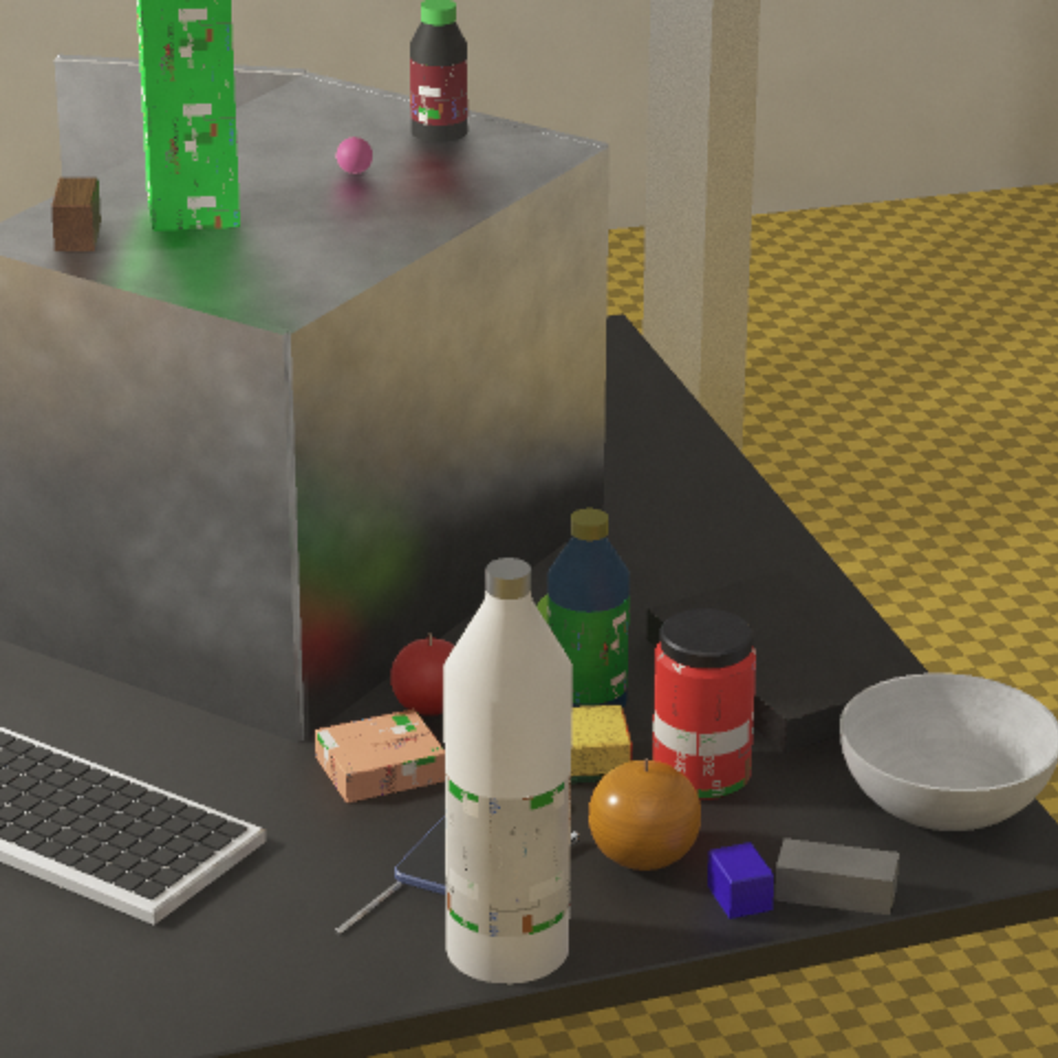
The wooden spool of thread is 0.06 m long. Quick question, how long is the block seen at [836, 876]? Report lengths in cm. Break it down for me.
Distance from the camera: about 231.8 cm
Opposite edges: (776, 869), (896, 884)
Apparent span = sqrt((896 - 776)^2 + (884 - 869)^2) = 121 px
Focal length: about 3160 px
Physical span = distance from the camera * apparent span / focal length = 231.8 * 121 / 3160 = 8.9 cm
